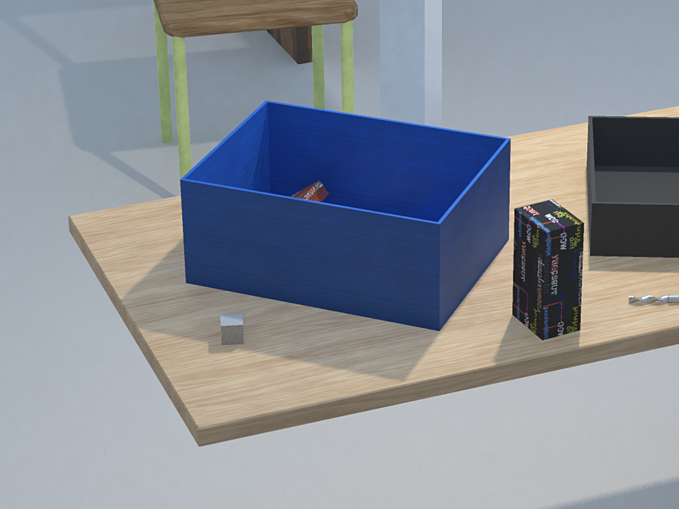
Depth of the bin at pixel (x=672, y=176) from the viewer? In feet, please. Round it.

About 12 ft.

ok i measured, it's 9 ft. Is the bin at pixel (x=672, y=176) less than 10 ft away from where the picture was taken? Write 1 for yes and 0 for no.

1

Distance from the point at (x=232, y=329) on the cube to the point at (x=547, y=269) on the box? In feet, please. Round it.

It comes to 1 ft.

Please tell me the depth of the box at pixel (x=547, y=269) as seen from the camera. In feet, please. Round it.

The depth is 8 ft.

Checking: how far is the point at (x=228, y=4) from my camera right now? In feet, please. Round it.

That's 13 ft.

